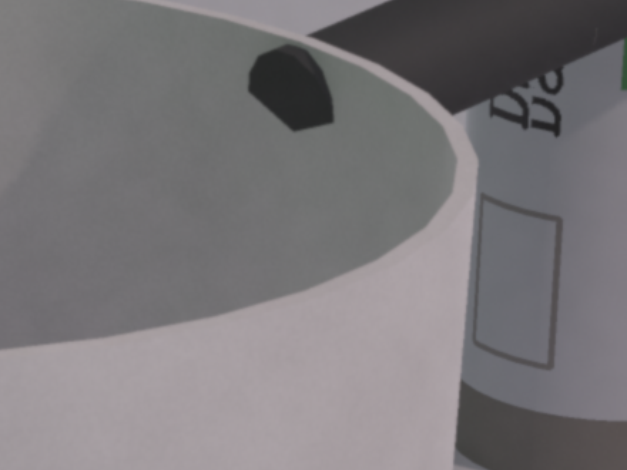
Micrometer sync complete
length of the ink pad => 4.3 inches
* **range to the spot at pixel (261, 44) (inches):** 27
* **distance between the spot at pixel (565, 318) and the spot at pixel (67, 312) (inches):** 5
